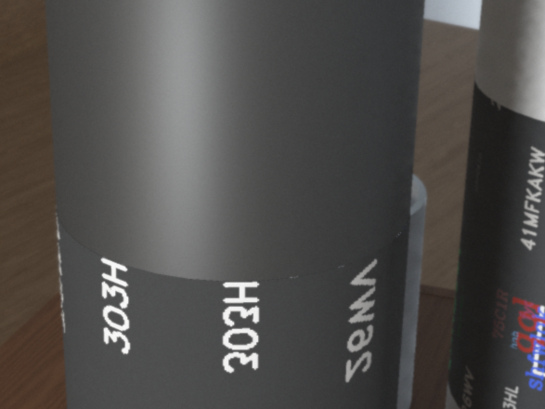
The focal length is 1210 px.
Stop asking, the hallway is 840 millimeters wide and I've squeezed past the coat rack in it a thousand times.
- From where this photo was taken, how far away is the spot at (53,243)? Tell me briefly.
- 3260 millimeters or so.
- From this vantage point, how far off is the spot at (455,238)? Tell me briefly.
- The depth is 3330 millimeters.
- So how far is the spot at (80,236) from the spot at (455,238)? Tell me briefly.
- Roughly 3102 millimeters.
